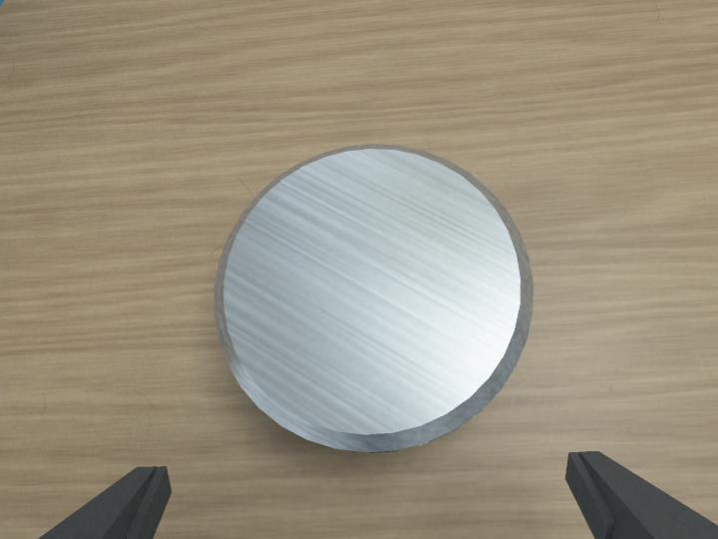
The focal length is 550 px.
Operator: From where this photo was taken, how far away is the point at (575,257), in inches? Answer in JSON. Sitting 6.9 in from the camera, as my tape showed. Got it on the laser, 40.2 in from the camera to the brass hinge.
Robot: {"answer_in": 6.9}
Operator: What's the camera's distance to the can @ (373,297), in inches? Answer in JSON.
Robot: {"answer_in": 5.5}
